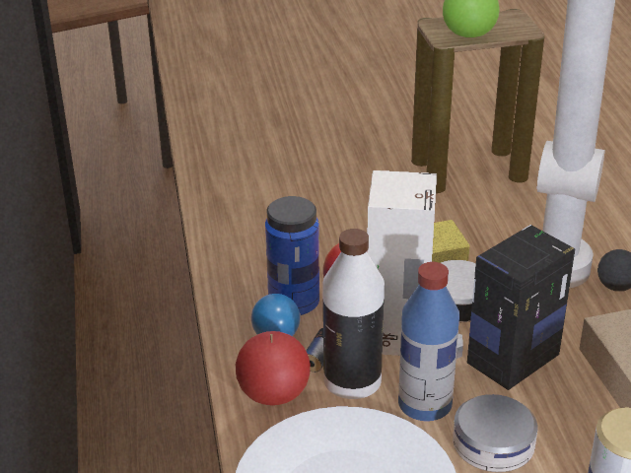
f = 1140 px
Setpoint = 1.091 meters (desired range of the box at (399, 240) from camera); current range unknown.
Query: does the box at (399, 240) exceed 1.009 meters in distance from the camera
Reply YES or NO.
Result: YES.
